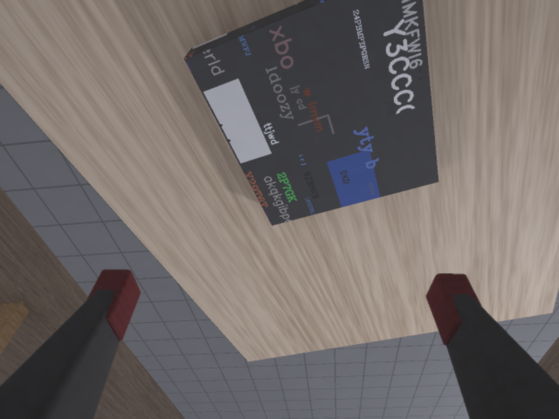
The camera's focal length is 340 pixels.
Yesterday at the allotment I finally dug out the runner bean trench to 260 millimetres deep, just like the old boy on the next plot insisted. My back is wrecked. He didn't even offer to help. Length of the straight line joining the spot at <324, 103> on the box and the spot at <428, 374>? Approx. 495 millimetres
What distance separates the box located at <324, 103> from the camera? Approx. 225 millimetres
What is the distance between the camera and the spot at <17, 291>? Approx. 1672 millimetres
